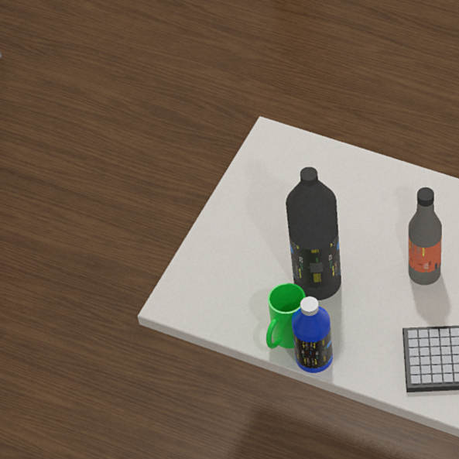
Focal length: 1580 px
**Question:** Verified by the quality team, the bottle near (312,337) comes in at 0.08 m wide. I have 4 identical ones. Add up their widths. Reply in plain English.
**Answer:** Going by the figure you gave, it's 0.32 m.

